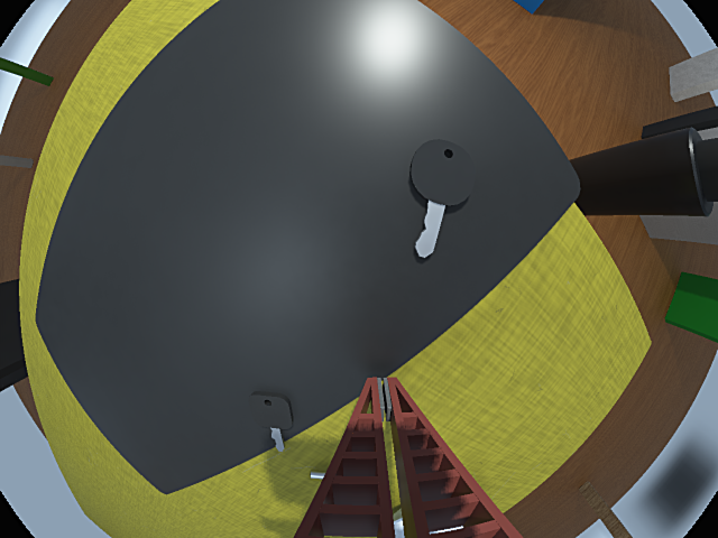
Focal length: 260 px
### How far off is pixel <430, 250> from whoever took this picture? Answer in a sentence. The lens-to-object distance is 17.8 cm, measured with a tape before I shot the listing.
The z-distance from the camera to pixel <430, 250> is 17.8 cm.

